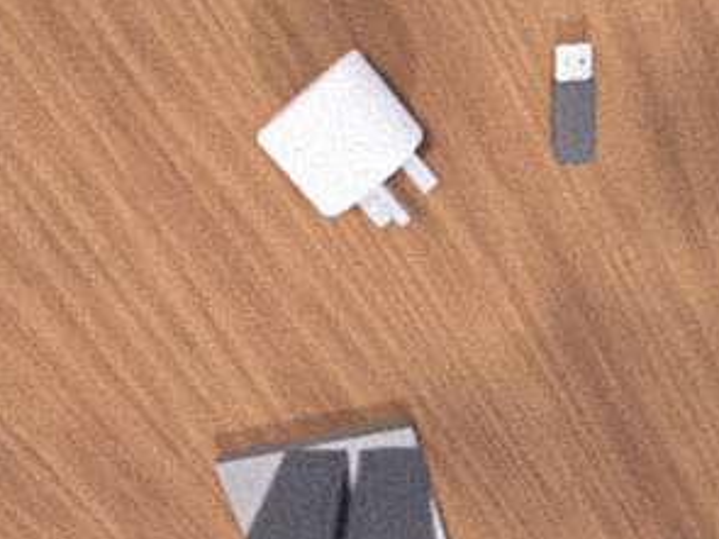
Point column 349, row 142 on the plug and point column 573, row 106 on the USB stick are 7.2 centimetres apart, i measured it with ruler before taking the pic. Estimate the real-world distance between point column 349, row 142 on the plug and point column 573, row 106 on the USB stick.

7.2 centimetres

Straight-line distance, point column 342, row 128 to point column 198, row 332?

10.8 centimetres

